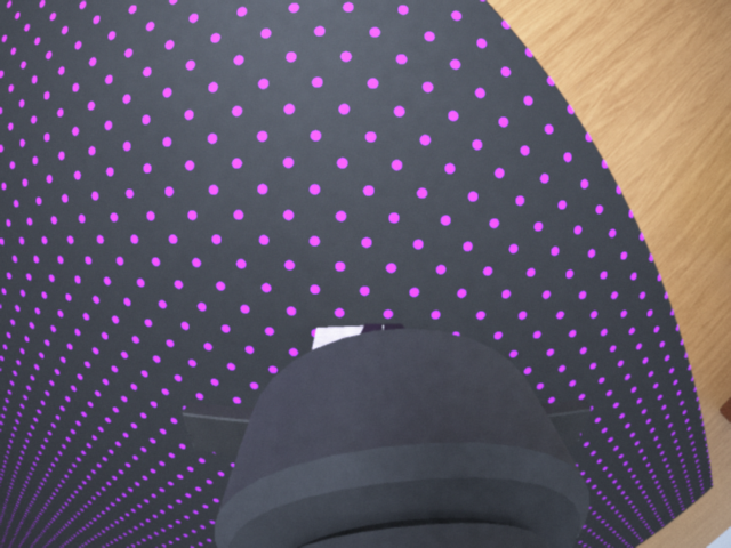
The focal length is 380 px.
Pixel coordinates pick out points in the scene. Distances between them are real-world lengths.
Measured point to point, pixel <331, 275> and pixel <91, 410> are 223 millimeters apart.
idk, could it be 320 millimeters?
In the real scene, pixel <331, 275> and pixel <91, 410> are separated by 223 millimeters, point to point.
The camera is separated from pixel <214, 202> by 177 millimeters.
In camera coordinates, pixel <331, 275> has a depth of 192 millimeters.
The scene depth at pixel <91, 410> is 226 millimeters.
